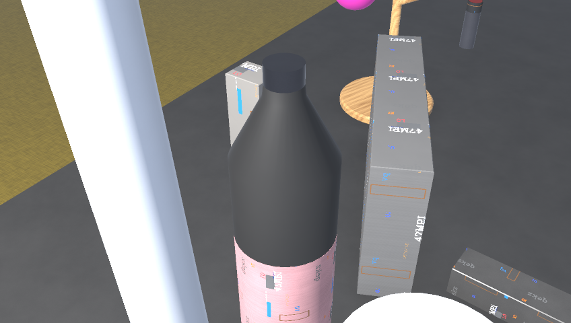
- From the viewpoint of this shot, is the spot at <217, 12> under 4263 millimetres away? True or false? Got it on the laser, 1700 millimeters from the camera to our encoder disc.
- True
